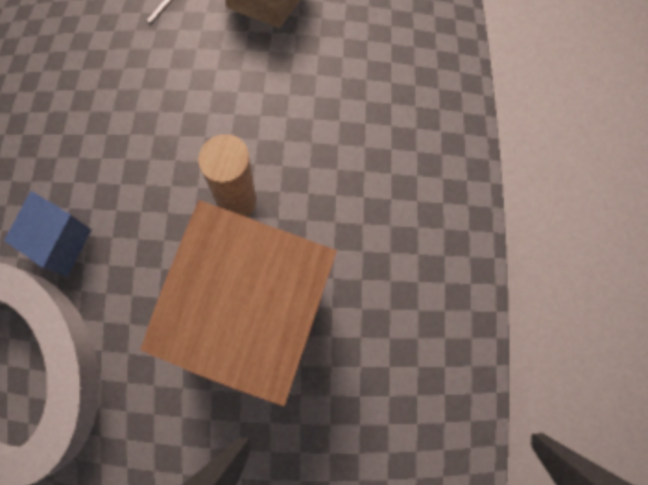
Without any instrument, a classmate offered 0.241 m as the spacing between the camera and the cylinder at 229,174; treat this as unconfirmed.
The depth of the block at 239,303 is 0.155 m.
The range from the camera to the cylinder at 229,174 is 0.183 m.
